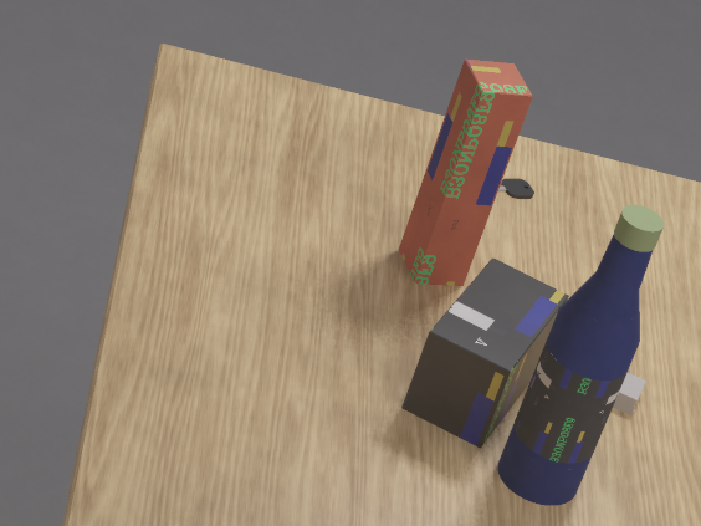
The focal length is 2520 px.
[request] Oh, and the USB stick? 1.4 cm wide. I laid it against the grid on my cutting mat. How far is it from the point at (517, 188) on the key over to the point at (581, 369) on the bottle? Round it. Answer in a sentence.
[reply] The vector from the point at (517, 188) on the key to the point at (581, 369) on the bottle has a length of 42 cm.
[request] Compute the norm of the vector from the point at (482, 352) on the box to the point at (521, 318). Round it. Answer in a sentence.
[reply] Measured in 3D, the distance from the point at (482, 352) on the box to the point at (521, 318) is 6 cm.
